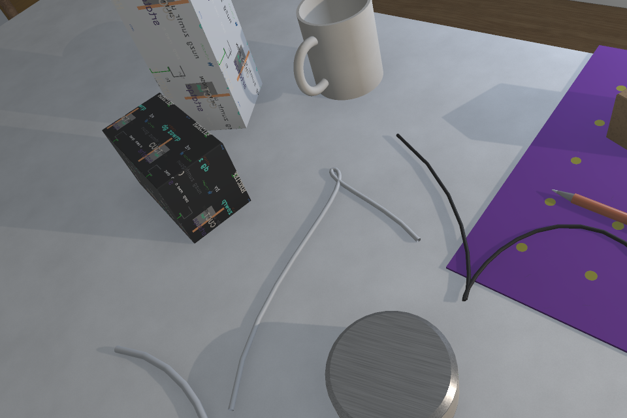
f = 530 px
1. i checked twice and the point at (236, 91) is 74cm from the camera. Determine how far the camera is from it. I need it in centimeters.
You said it's 74 cm.
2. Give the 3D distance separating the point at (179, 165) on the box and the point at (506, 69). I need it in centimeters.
It comes to 45.7 cm.
